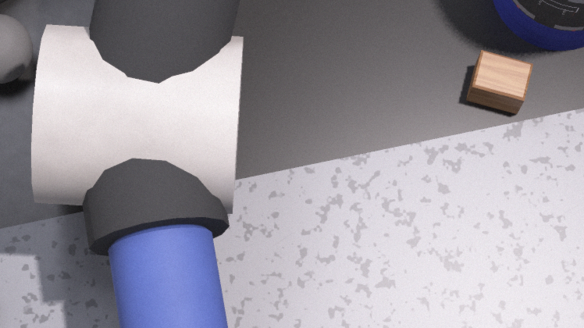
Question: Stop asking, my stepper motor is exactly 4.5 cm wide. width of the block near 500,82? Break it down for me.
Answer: Depth ≈ 118.7 cm
Edge pixels: (472, 74), (526, 89)
Size in pixels = sqrt((526 - 472)^2 + (89 - 74)^2) = 56 px
Focal length ≈ 1930 px
Physical size = depth * size in pixels / focal length = 118.7 * 56 / 1930 = 3.4 cm
